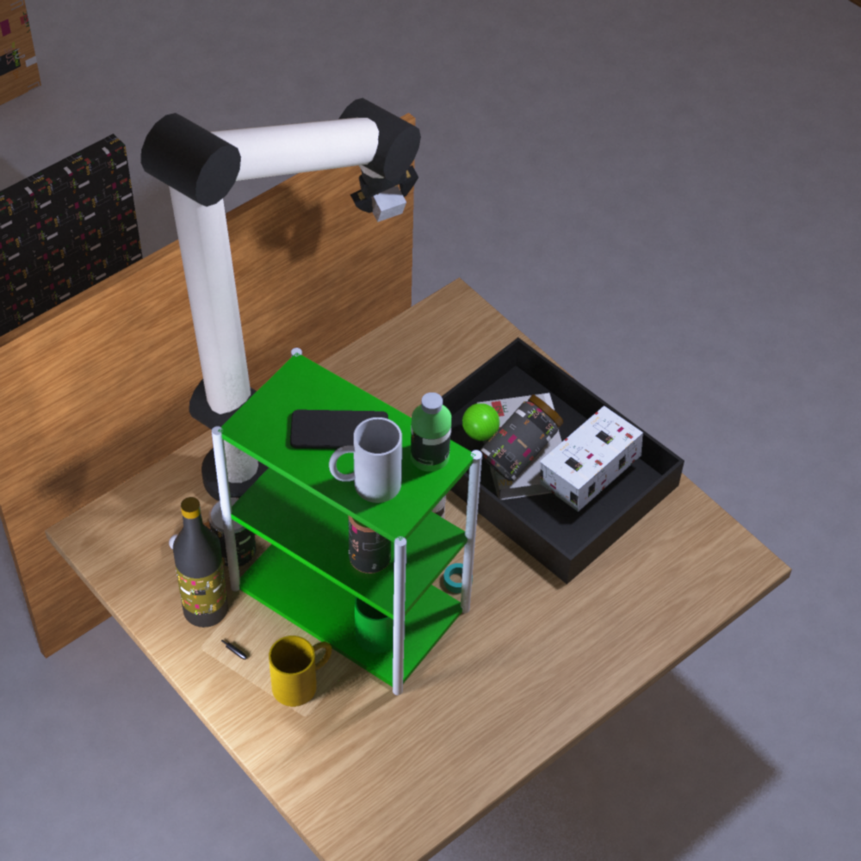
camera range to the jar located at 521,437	3.01 m.
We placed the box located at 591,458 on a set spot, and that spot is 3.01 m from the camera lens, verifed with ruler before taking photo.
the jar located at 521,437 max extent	0.14 m.
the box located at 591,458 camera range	3.01 m.
